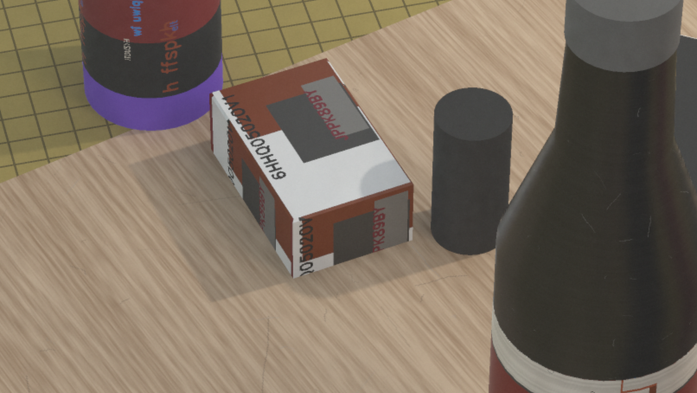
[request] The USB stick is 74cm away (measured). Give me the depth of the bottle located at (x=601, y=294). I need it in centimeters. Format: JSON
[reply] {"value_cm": 91.2}
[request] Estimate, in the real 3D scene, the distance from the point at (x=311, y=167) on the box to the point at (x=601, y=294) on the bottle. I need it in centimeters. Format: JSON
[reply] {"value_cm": 22.6}
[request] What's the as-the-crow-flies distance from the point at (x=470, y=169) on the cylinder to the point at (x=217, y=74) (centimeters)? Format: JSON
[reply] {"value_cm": 11.7}
